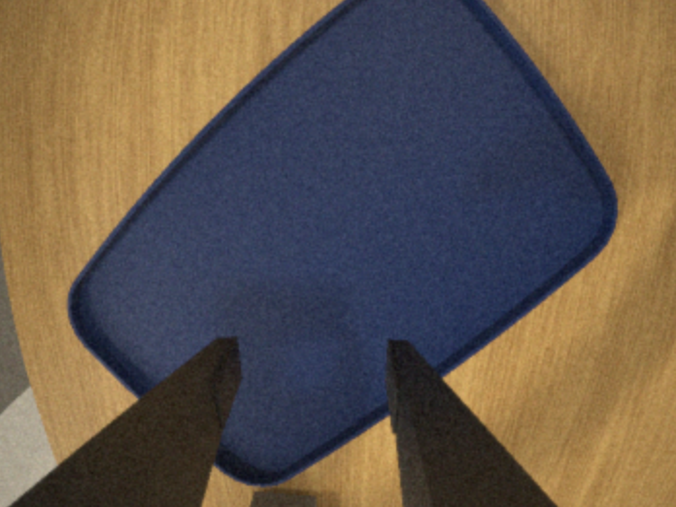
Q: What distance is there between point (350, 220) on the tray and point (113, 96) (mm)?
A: 154
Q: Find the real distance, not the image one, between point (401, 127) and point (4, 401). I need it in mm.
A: 701
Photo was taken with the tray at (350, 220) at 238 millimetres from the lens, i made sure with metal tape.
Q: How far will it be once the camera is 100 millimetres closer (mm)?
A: 138
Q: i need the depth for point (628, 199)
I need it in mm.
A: 229
